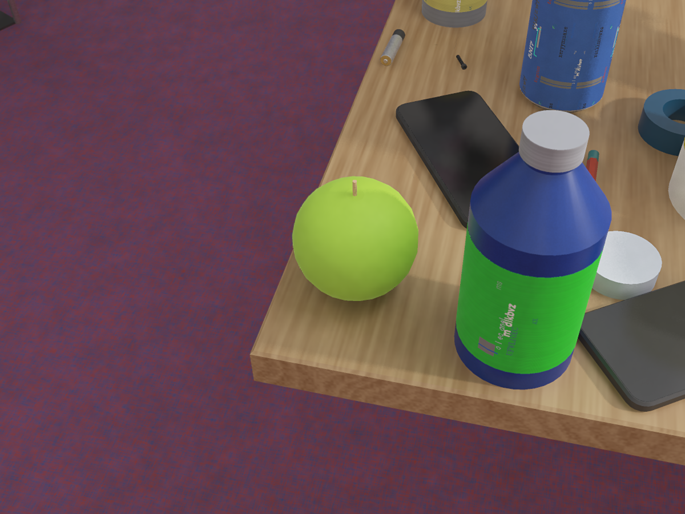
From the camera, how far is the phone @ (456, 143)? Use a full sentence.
The phone @ (456, 143) is at a depth of 60.7cm.
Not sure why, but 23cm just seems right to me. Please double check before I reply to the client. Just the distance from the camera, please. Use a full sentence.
The distance from the camera to the phone @ (456, 143) is 60.7cm.
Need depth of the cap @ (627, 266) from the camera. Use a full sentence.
Along the camera's viewing axis, the cap @ (627, 266) is 50.7cm out.
